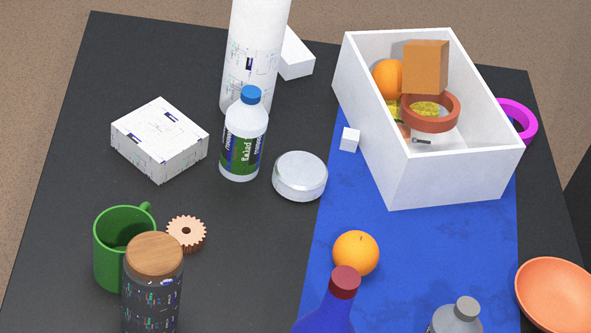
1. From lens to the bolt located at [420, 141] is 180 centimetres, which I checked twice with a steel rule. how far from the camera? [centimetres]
180cm
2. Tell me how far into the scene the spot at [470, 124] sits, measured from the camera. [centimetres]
roughly 180.5cm
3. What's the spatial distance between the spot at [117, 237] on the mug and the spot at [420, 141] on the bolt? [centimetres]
roughly 69.4cm
